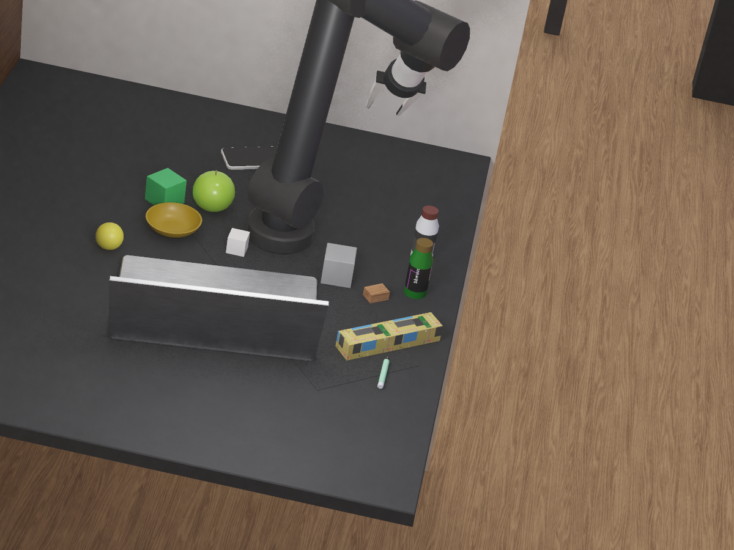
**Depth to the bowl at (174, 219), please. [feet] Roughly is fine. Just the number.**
11

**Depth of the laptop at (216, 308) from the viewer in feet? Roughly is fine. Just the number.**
10

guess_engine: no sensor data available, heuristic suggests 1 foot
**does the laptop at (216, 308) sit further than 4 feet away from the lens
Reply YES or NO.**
YES

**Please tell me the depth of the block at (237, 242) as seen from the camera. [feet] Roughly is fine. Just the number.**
11

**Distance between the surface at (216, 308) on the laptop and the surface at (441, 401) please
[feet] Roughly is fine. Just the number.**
4

